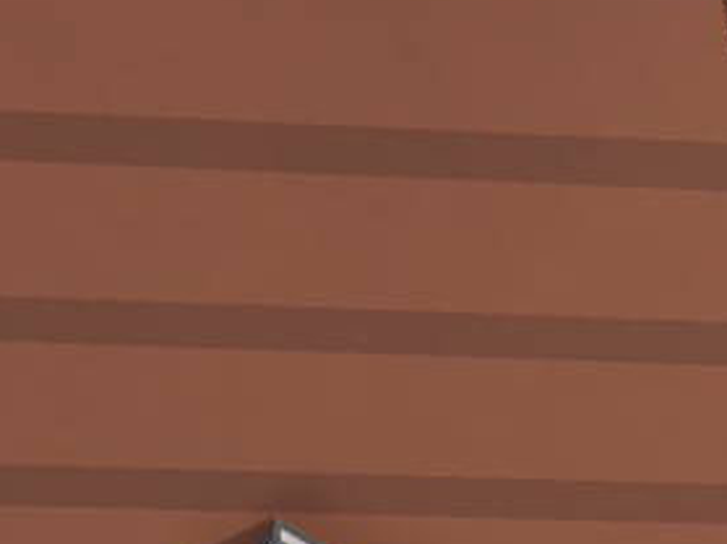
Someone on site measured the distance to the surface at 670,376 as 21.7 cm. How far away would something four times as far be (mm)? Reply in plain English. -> That comes to 868 mm.
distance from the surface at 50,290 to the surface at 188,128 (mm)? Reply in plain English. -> 47 mm
